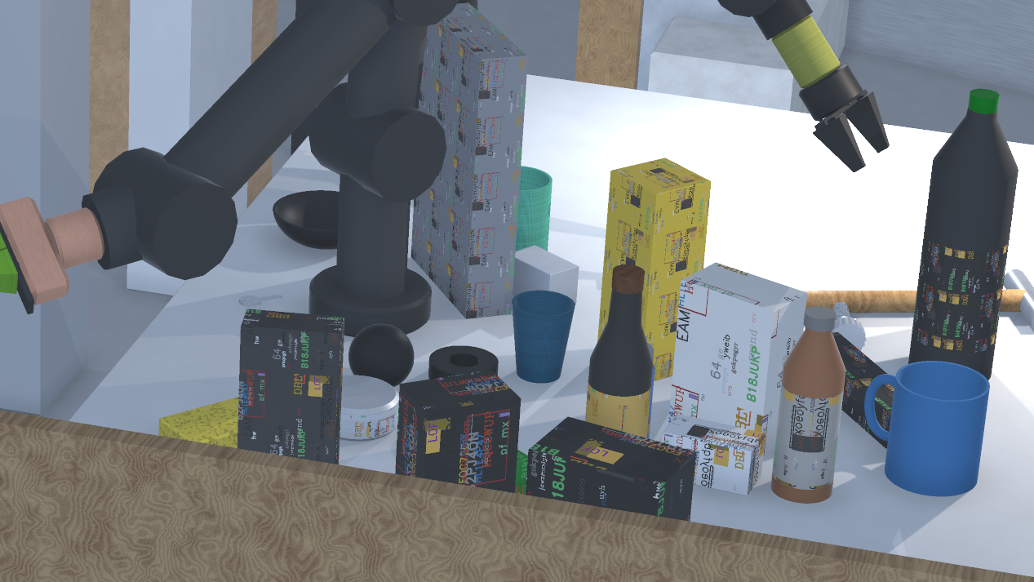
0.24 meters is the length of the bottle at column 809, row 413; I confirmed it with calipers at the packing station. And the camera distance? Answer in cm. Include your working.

Actual span = 24.0 cm (given)
Opposite edges: (800, 502), (820, 306)
Span in pixels = sqrt((820 - 800)^2 + (502 - 306)^2) = 197 px
Focal length: about 3270 px
Depth = focal length * actual span / span in pixels = 3270 * 24.0 / 197 = 398.4 cm
